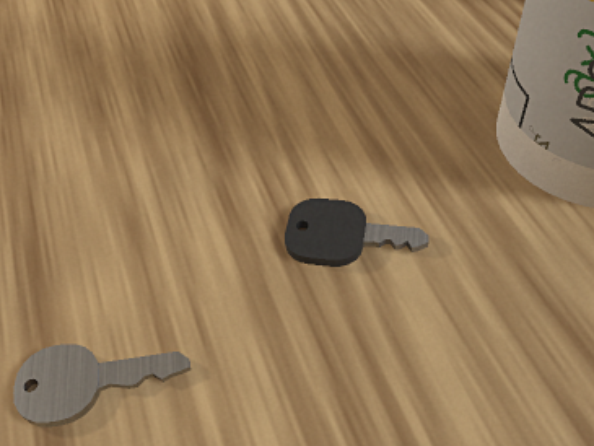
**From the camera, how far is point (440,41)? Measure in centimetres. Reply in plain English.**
The scene depth at point (440,41) is 26.7 cm.

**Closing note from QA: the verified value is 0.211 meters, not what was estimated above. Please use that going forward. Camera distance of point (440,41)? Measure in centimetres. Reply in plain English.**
Measured from the camera, point (440,41) is 21.1 cm away.

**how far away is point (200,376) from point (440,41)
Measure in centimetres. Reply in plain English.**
In the real scene, point (440,41) and point (200,376) are separated by 13 cm, point to point.

